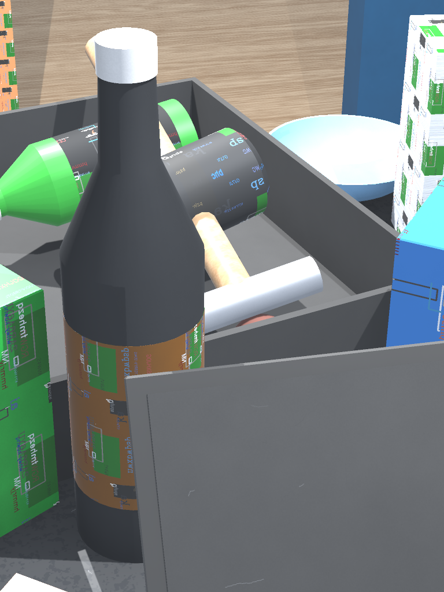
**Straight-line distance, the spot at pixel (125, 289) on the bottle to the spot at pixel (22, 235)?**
approx 44.1 cm

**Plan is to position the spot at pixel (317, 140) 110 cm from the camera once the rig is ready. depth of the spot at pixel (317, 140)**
Close to 118.1 cm.

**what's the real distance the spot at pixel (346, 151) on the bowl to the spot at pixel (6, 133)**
It comes to 31.7 cm.

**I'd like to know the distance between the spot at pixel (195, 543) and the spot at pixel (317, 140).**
Approximately 66.7 cm.

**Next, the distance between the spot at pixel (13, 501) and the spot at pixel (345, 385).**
approx 24.4 cm

